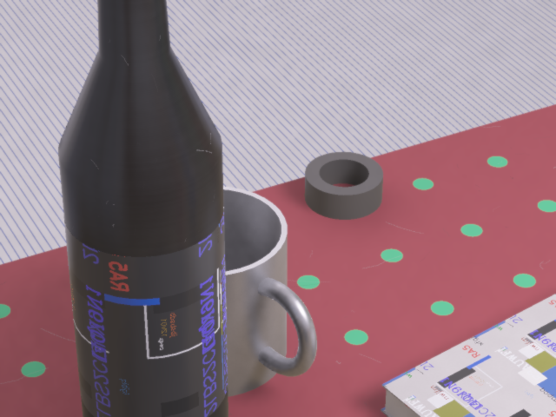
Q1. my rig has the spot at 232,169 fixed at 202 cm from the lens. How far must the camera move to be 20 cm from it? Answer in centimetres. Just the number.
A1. 182

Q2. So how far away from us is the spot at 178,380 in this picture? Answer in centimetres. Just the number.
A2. 60

